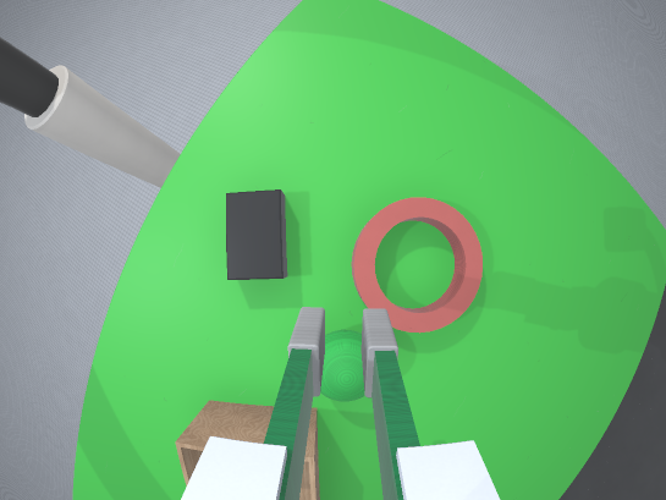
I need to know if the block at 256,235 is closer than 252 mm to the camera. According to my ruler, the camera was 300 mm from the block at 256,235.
nope
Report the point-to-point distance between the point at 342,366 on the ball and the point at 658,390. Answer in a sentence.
The distance from the point at 342,366 on the ball to the point at 658,390 is 690 mm.
